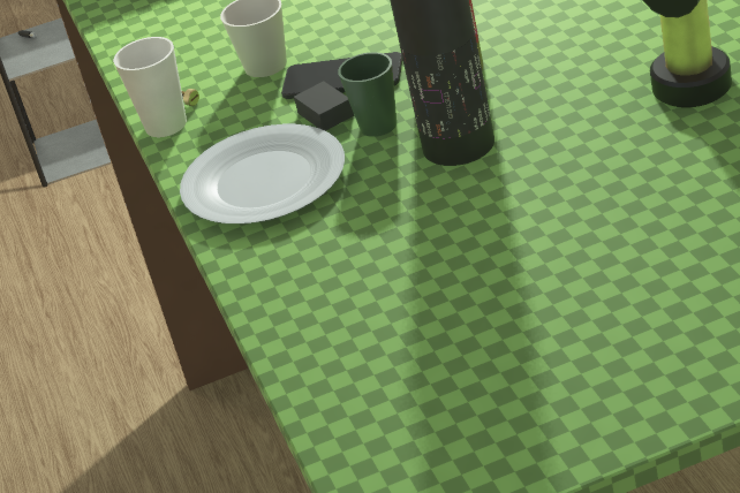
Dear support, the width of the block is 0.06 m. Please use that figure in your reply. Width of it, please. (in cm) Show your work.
True size ≈ 6.0 cm (given)
No estimate is needed, so the answer is 6.0 cm.
